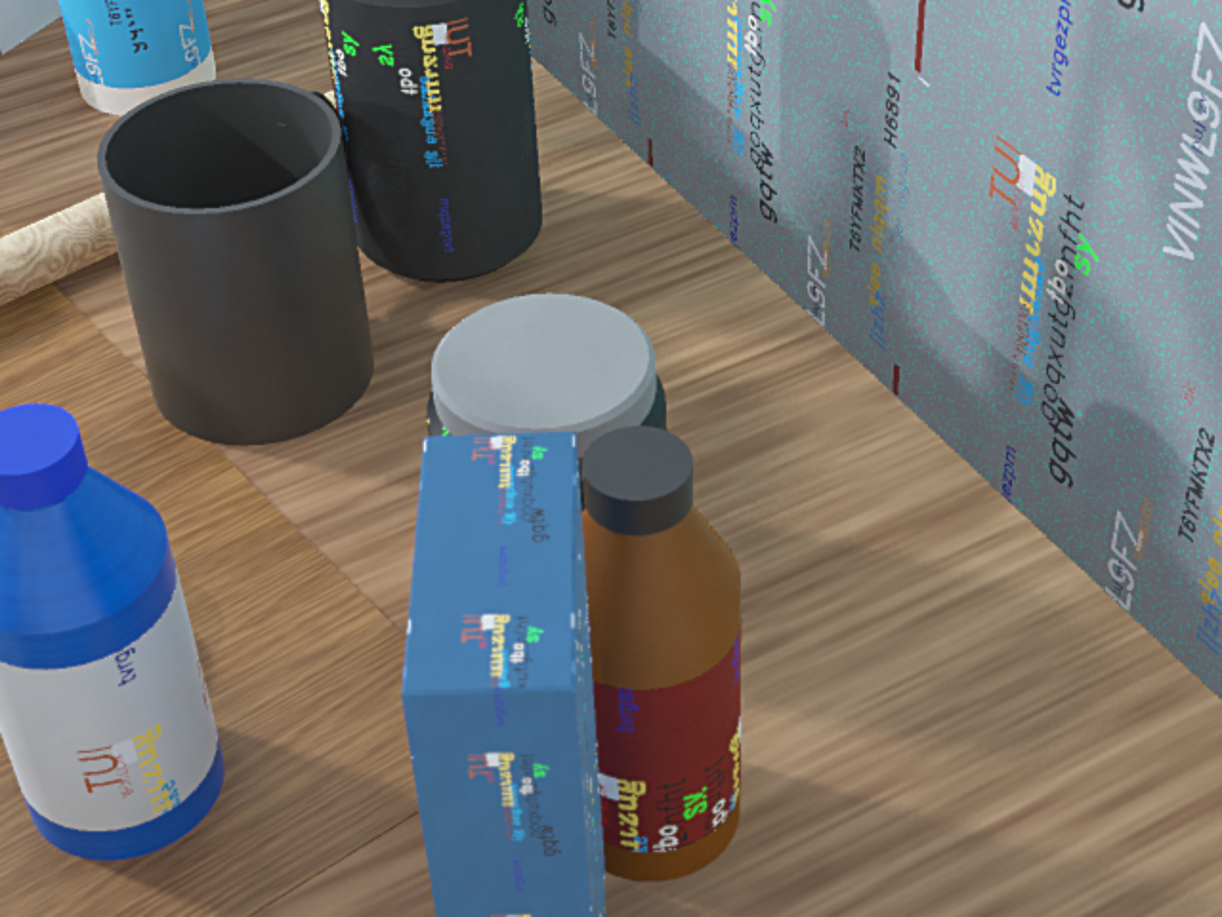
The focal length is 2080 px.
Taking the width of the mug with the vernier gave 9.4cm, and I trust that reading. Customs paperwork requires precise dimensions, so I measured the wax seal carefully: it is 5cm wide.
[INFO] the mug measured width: 9.4cm
